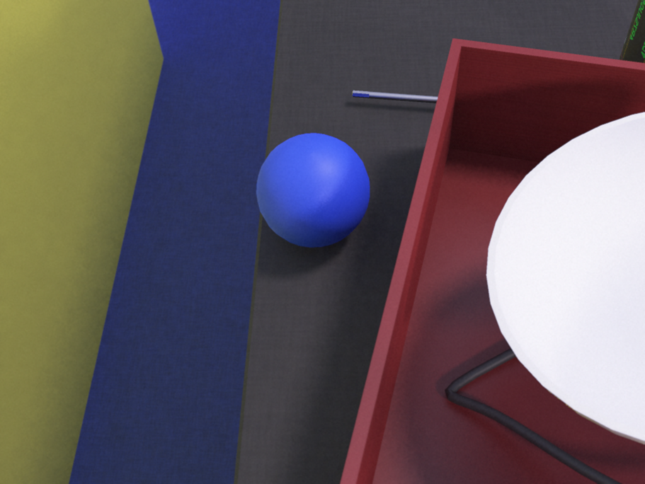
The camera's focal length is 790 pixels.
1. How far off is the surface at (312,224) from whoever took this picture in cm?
37 centimeters
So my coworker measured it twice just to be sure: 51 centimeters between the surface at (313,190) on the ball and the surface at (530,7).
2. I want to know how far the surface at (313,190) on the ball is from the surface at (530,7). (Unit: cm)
51 centimeters
